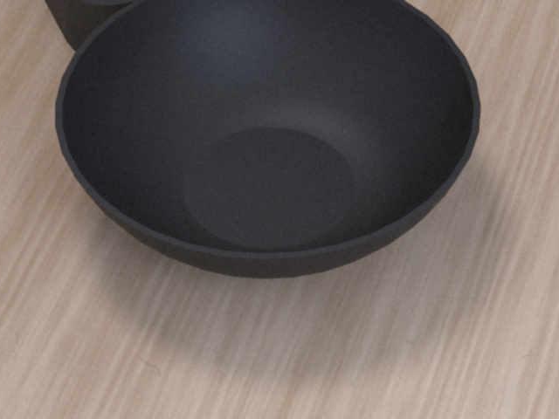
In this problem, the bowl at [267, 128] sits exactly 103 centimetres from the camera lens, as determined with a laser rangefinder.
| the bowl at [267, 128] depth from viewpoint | 103 centimetres |
